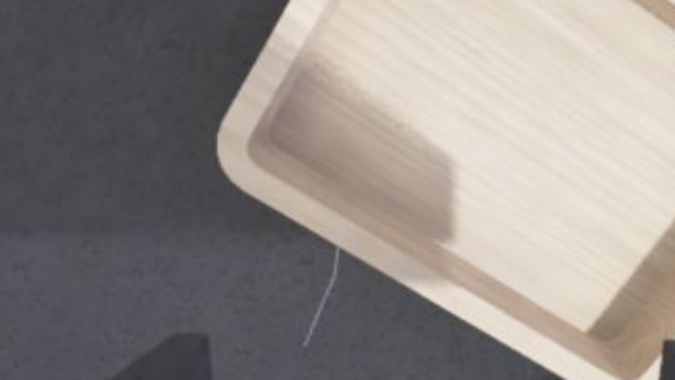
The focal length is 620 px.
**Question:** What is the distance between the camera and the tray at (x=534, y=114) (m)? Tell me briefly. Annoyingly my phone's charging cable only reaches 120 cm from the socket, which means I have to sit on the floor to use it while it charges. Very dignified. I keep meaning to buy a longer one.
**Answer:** About 0.134 metres.

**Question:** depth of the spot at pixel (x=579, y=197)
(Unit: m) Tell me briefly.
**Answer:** 0.137 metres, roughly.

